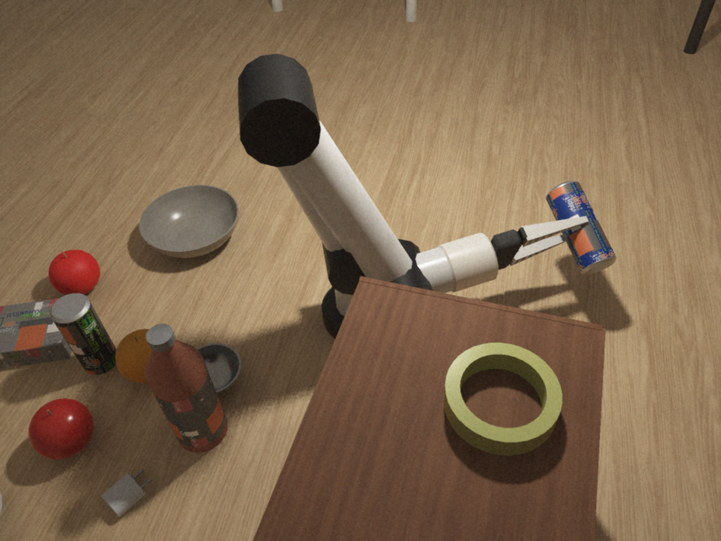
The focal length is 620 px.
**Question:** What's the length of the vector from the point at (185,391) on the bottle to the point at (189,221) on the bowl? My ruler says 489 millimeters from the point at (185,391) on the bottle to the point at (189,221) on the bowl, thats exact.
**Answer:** 489 millimeters

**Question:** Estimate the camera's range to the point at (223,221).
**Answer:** Roughly 1138 millimeters

